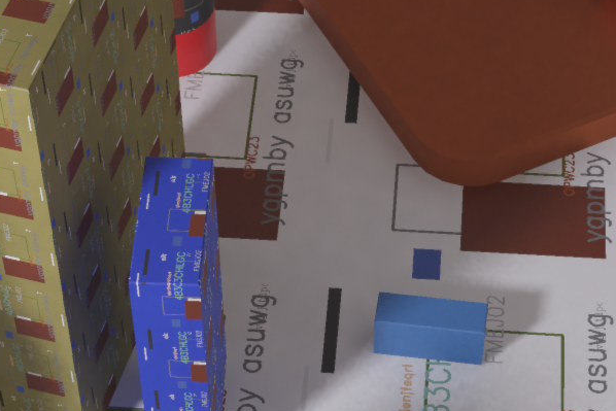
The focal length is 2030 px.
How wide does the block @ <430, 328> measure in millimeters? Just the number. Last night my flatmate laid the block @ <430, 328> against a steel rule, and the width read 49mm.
49

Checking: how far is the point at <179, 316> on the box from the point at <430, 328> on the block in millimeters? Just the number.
266

